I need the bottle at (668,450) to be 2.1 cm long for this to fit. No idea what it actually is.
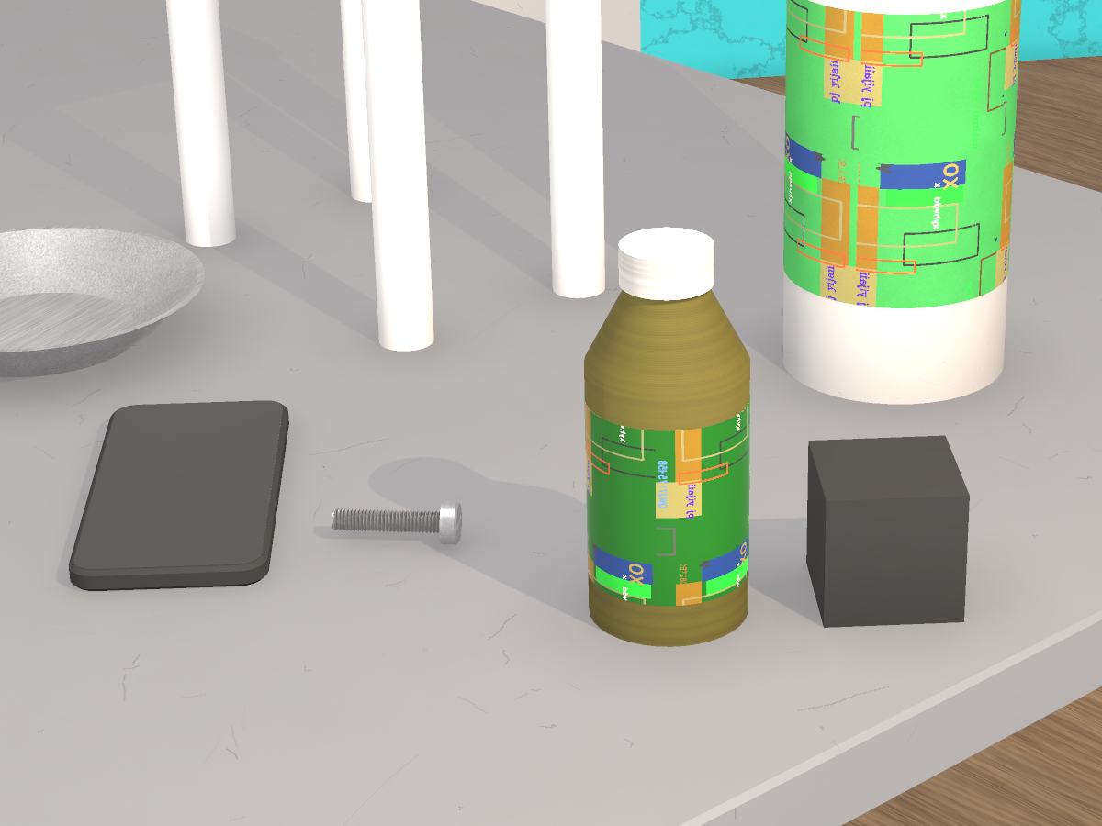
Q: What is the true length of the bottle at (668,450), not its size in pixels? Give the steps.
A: Distance ≈ 87.7 cm
Edge pixels: (667, 228), (667, 646)
Size in the image = 646 - 228 = 418 px
Focal length ≈ 2740 px
True size = distance * size in the image / focal length = 87.7 * 418 / 2740 = 13.4 cm
